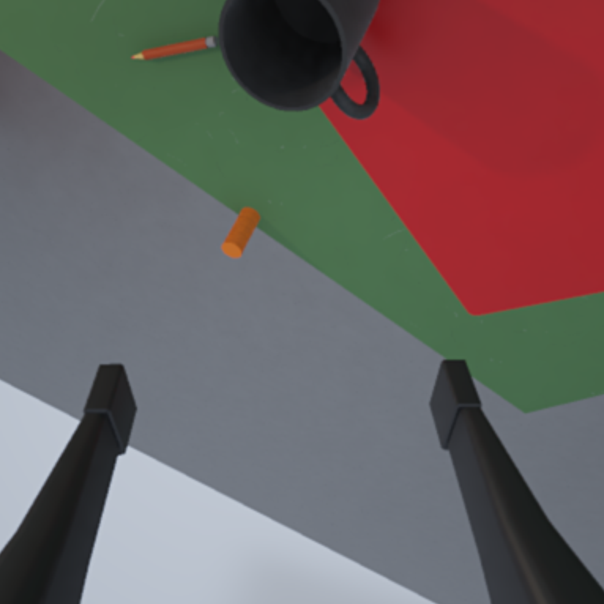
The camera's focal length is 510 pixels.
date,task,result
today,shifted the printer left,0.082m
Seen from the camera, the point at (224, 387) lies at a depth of 2.905m.
